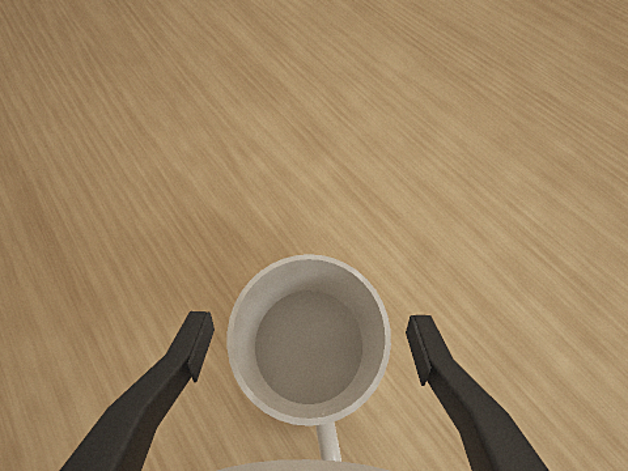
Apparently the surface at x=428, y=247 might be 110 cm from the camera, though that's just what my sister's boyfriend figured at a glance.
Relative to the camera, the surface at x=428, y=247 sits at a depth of 26.8 cm.
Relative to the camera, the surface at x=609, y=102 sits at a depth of 34.3 cm.
